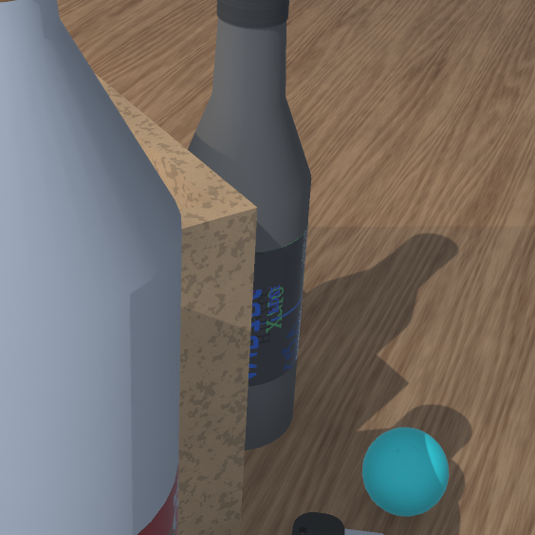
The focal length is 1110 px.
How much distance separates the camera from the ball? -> approximately 49 centimetres
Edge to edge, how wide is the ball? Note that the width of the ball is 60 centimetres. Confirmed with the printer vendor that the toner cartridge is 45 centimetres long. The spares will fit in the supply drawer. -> Roughly 4 centimetres. The 60 centimetres figure must have the wrong number or unit.
